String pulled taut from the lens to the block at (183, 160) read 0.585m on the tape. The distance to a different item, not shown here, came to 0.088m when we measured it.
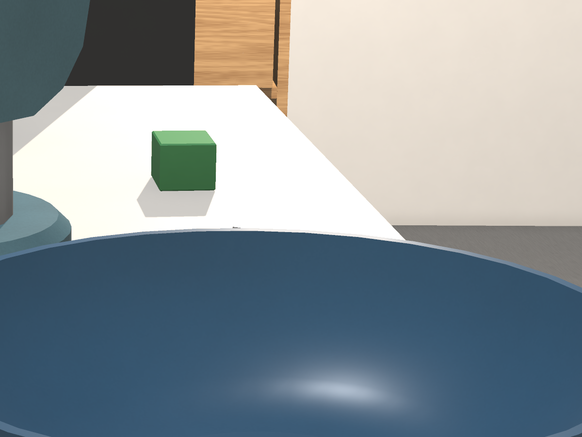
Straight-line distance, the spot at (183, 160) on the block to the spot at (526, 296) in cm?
21.9

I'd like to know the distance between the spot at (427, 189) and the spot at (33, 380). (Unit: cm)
268.4

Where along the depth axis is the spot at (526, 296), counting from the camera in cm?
38.5

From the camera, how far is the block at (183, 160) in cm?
58.5

